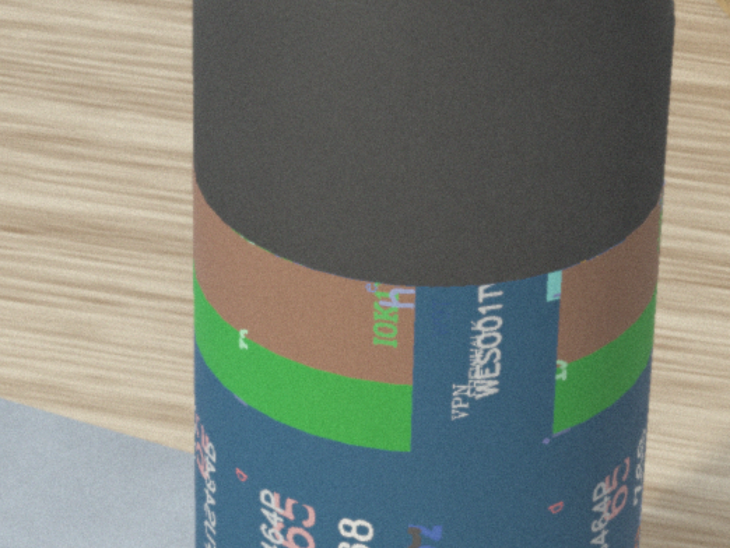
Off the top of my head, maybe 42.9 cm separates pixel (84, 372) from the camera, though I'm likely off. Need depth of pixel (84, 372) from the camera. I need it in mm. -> 634 mm
